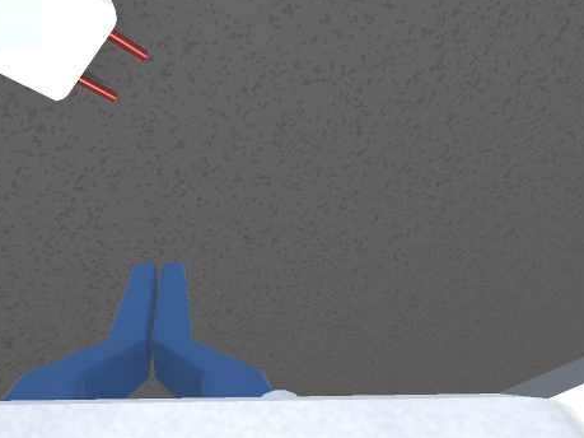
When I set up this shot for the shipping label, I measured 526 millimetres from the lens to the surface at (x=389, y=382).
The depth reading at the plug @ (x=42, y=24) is 140 millimetres.
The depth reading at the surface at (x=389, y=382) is 526 millimetres.
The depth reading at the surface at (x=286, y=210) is 274 millimetres.
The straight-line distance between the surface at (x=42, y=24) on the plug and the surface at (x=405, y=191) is 217 millimetres.
